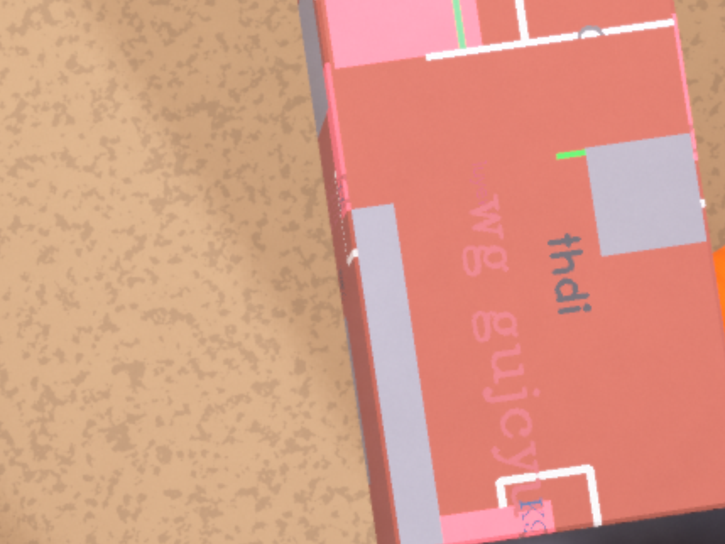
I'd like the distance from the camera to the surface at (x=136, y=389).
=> 103.6 cm
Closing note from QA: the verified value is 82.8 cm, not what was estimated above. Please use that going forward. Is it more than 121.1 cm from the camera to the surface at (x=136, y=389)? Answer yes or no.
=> no
